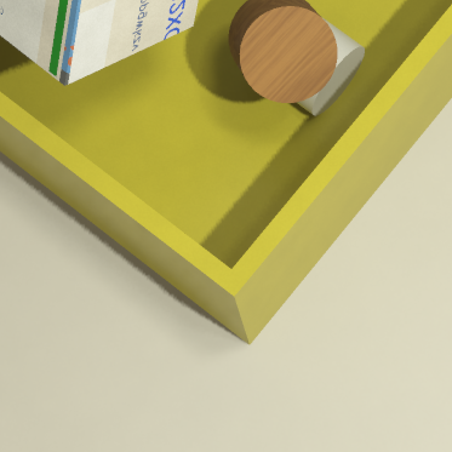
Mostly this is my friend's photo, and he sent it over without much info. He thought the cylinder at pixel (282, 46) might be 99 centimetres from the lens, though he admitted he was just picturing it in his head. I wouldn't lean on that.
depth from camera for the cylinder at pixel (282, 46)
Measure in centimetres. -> approximately 77.4 centimetres
